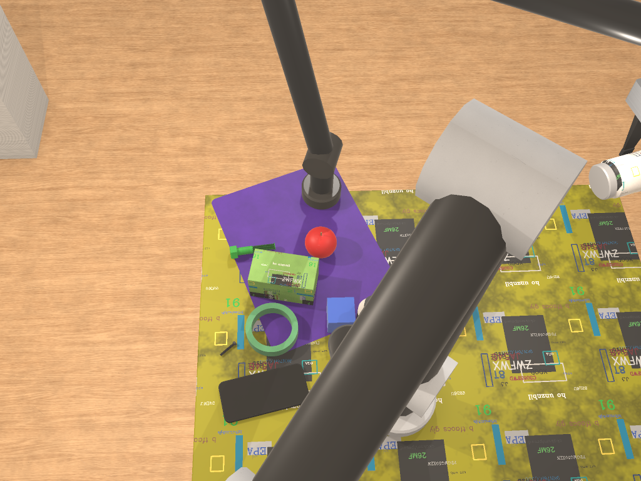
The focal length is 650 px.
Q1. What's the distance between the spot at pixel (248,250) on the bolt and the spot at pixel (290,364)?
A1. 9.7 inches

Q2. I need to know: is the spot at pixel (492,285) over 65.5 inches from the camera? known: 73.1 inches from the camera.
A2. yes

